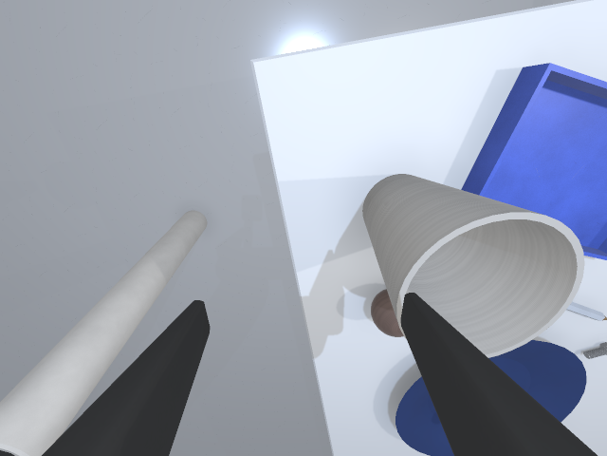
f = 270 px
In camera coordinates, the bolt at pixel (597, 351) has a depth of 11.8 inches.
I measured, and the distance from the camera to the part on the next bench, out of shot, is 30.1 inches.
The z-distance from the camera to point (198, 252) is 41.2 inches.
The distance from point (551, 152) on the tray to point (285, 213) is 8.4 inches.
